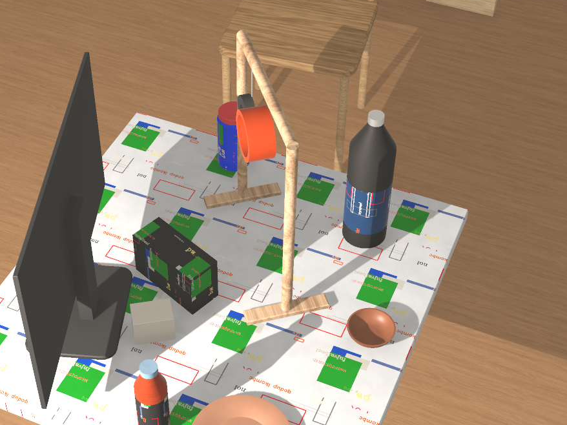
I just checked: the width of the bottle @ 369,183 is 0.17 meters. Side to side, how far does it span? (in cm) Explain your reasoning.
True span = 17.0 cm (as stated)
No estimate is needed, so the answer is 17.0 cm.
